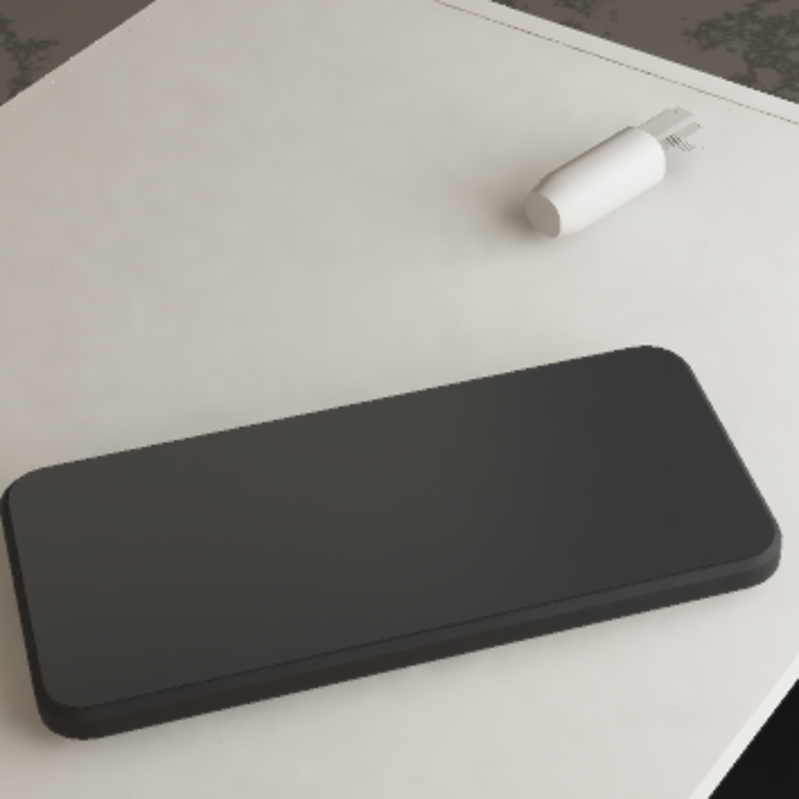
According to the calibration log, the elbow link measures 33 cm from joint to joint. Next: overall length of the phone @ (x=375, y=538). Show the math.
Distance ≈ 44.3 cm
Endpoints: (21, 614), (739, 454)
Size in pixels = √((739 - 21)² + (614 - 454)²) = 736 px
Focal length ≈ 2270 px
Real size = distance × size in pixels / focal length = 44.3 × 736 / 2270 = 14.4 cm
